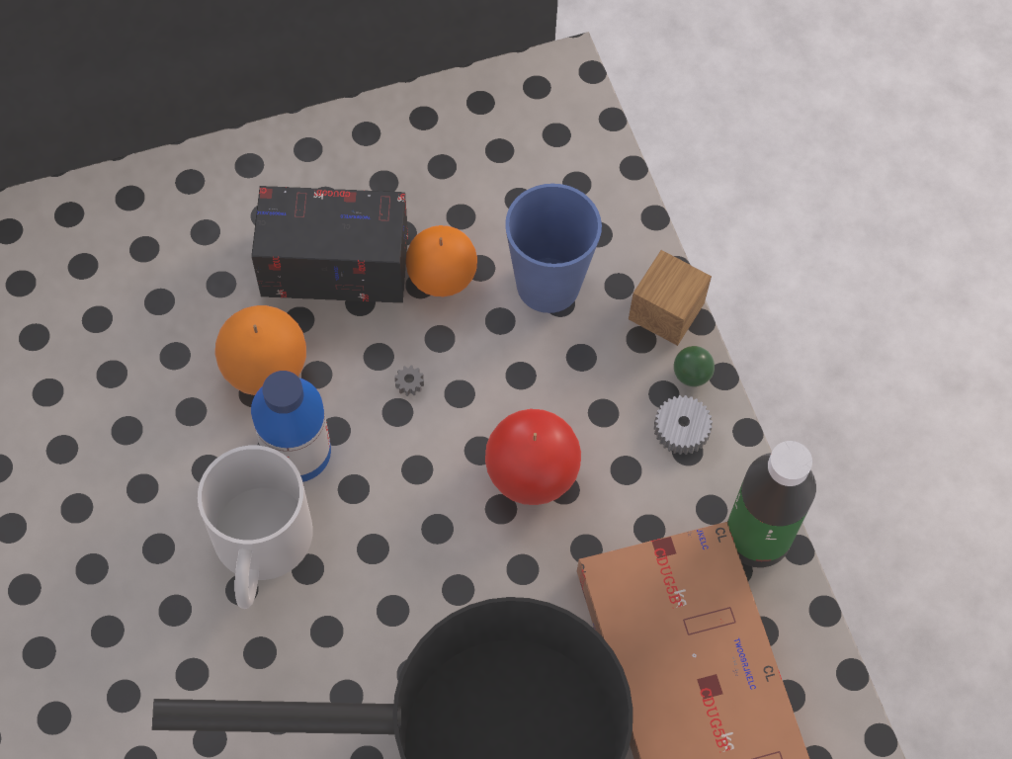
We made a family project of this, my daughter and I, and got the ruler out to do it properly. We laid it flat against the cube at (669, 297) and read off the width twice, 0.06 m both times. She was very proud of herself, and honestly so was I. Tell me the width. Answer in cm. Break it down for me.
True size = 6.0 cm (from the question)
There's nothing to calculate: the width is 6.0 cm.
